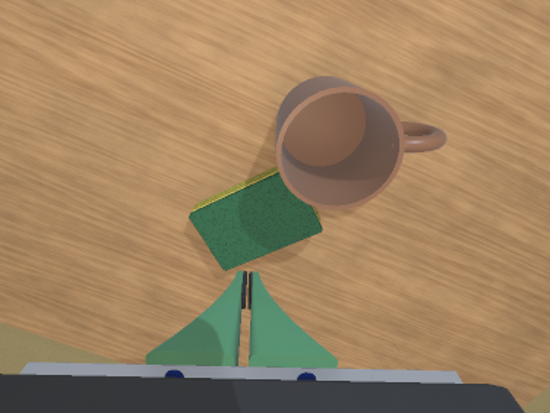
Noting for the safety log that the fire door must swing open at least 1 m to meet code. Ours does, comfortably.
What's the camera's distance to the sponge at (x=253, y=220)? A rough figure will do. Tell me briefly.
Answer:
Close to 0.27 m.
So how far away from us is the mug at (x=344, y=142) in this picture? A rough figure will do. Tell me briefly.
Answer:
Approximately 0.27 m.
